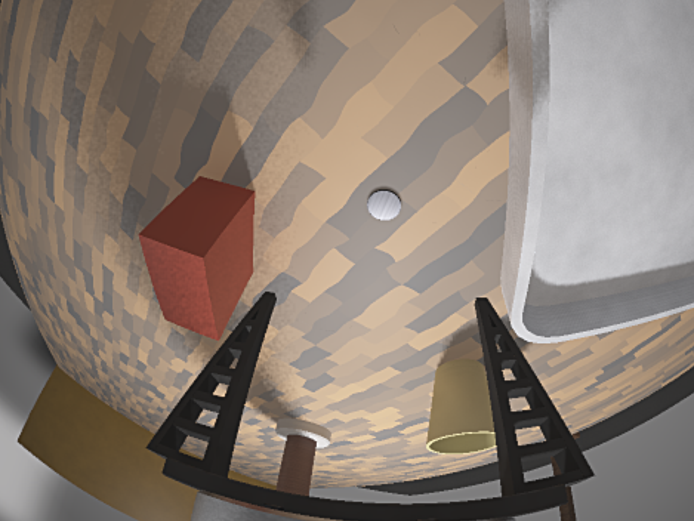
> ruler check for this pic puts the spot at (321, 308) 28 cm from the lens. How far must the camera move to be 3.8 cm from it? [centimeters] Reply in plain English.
That would be 24.2 cm.
